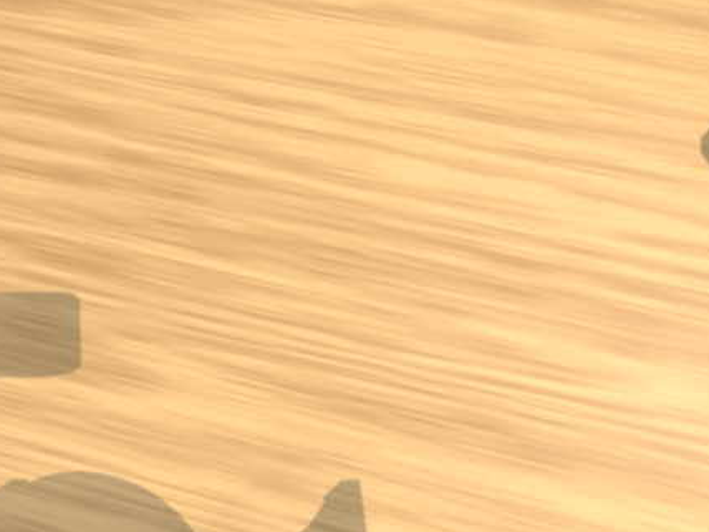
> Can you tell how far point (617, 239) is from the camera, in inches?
10.4 inches
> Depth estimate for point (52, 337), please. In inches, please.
10.6 inches
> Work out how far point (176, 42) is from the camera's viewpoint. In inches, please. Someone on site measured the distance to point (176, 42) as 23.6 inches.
23.6 inches
